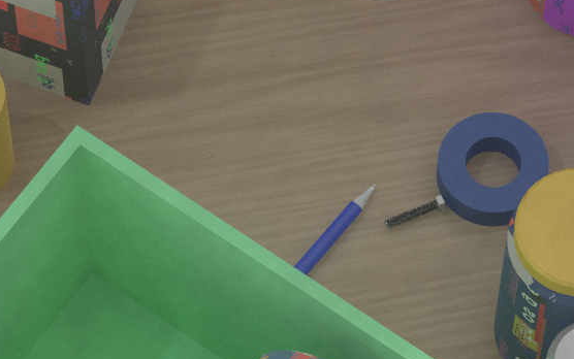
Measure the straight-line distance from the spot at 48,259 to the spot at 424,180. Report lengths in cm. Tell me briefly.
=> Going straight from the spot at 48,259 to the spot at 424,180 covers 24 centimetres.
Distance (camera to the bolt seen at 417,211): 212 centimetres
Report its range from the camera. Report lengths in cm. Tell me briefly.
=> In camera coordinates, the bolt seen at 417,211 has a depth of 212 centimetres.
